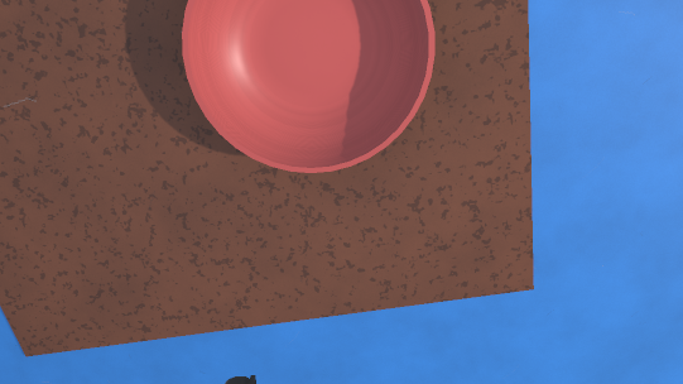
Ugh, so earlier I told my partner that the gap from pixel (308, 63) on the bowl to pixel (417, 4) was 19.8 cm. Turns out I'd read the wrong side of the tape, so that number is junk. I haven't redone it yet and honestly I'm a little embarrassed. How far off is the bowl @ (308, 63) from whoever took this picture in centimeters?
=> About 29.7 cm.
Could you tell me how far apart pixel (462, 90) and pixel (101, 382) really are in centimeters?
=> Around 33 cm, point to point.
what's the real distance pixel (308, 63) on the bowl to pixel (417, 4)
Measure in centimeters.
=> Looks like 6.8 cm.
